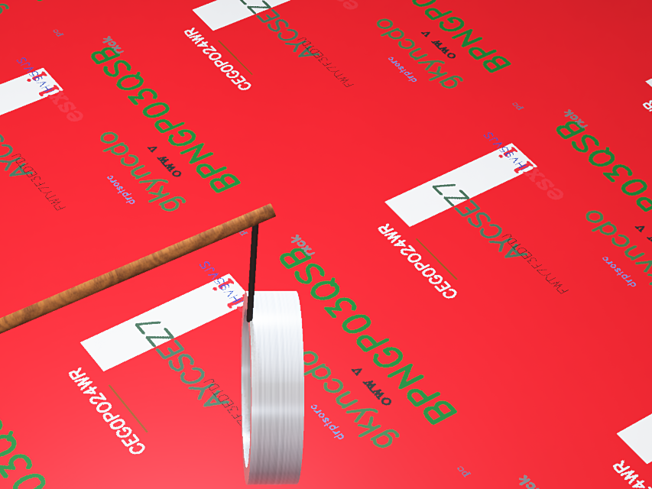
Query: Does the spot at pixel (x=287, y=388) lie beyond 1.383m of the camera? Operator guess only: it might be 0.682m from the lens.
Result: nope
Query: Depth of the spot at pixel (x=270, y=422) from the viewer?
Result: 0.93m
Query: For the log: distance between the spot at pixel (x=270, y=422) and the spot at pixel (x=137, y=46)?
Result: 0.617m
